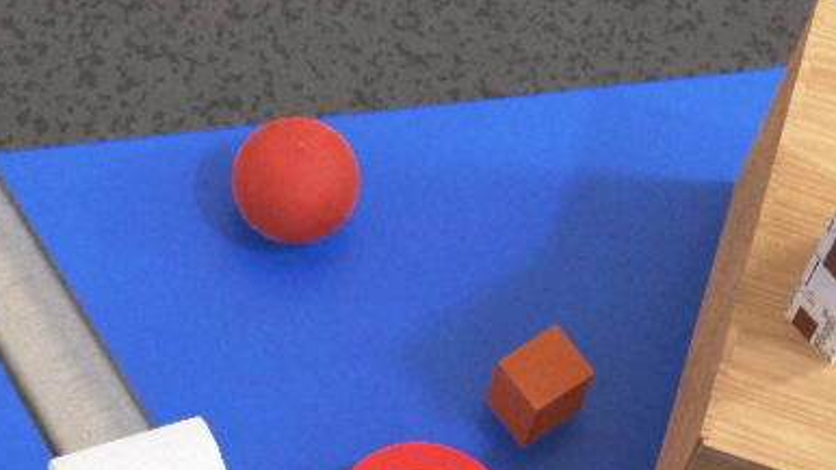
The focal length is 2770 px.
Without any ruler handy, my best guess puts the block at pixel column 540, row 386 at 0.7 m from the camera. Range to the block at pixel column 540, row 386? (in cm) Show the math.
Physical size: about 6.4 cm
Opposite edges: (497, 414), (581, 357)
Size in pixels = sqrt((581 - 497)^2 + (414 - 357)^2) = 102 px
Depth = focal length * physical size / size in pixels = 2770 * 6.4 / 102 = 173.8 cm
